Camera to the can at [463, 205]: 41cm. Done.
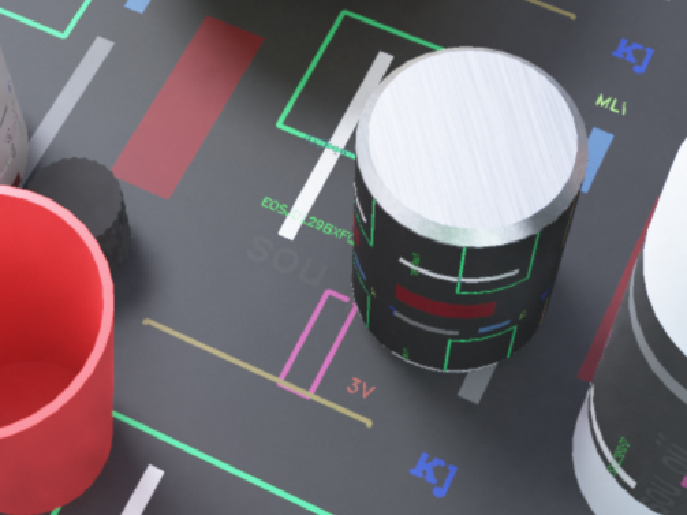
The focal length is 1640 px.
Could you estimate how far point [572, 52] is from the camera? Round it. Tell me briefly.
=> Depth: 54cm.
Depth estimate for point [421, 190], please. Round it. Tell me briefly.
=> 41cm.
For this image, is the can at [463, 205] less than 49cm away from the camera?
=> Yes
